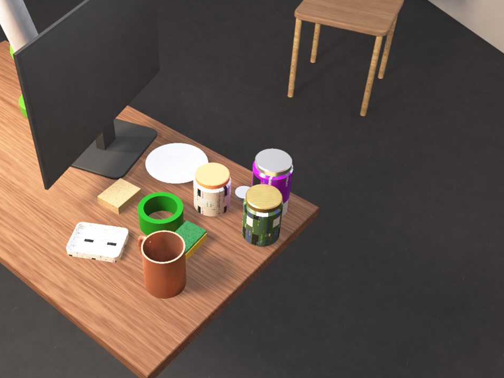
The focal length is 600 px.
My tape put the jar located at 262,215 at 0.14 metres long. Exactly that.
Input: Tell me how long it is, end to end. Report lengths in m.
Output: 0.14
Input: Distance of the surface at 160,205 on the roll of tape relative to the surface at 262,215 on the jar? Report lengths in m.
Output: 0.27
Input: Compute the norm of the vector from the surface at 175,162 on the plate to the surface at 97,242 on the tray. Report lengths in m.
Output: 0.32
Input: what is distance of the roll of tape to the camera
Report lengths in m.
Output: 1.43
